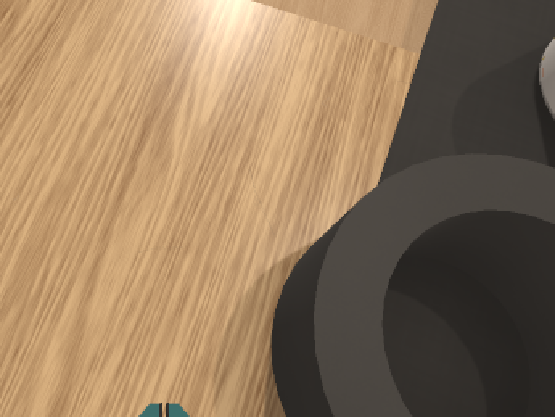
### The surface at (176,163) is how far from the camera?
I'd say 0.19m.

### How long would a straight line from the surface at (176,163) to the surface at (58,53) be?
Close to 0.073m.

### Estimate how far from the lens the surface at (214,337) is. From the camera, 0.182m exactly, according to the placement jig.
Depth: 0.182m.

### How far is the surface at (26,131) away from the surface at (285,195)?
0.117m

